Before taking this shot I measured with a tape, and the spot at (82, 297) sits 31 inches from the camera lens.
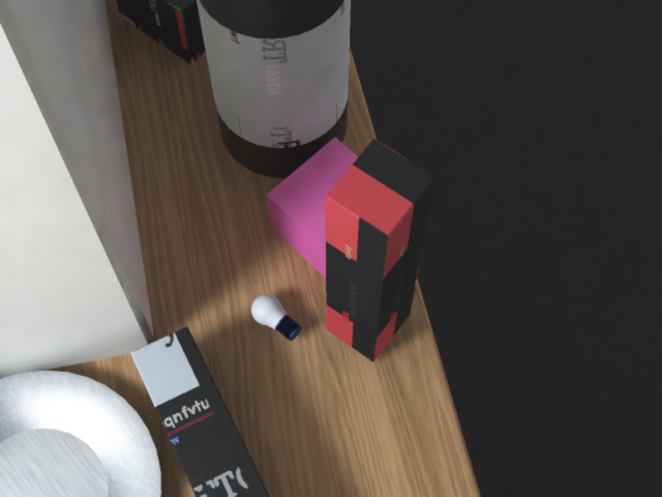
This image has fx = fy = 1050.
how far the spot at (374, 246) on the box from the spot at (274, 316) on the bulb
Straight line: 8.5 inches.

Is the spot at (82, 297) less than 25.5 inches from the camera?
No.

